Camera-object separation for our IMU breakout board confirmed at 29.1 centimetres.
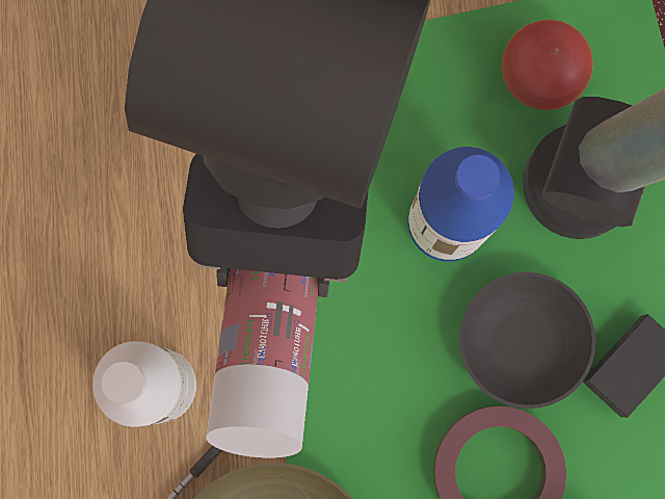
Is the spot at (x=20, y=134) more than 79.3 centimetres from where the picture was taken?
yes
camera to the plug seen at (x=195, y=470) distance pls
around 102.1 centimetres
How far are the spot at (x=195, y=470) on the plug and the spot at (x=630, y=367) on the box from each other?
around 37.8 centimetres
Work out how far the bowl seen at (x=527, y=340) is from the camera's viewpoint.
around 103.9 centimetres
